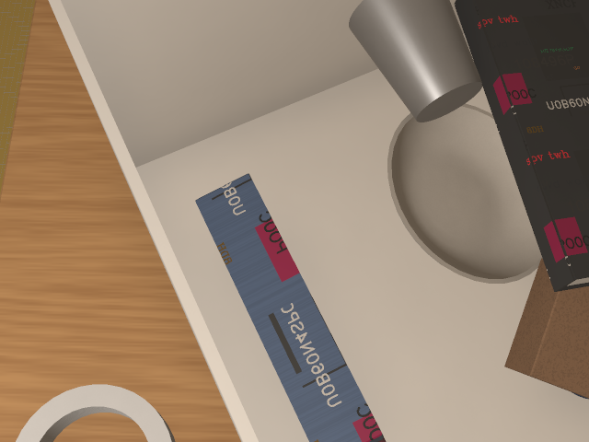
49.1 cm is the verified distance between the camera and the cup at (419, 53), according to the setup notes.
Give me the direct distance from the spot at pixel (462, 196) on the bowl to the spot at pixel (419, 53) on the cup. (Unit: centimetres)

11.5

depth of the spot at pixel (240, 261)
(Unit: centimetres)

48.9

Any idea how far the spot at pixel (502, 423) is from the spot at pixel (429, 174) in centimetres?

18.7

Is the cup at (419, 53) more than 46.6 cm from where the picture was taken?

Yes

